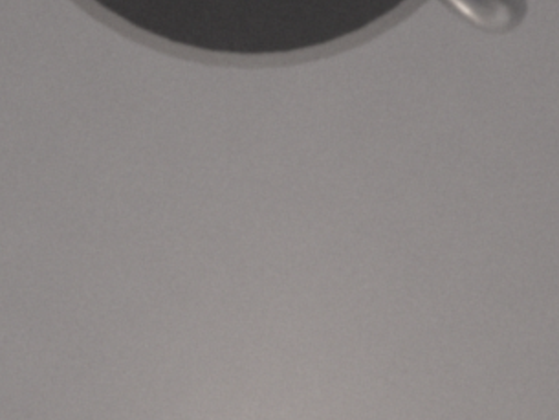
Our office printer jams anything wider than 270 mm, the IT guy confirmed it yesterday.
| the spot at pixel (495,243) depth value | 329 mm. |
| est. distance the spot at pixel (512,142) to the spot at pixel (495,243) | 47 mm. |
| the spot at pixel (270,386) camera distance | 380 mm. |
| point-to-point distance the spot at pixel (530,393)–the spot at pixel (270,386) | 117 mm. |
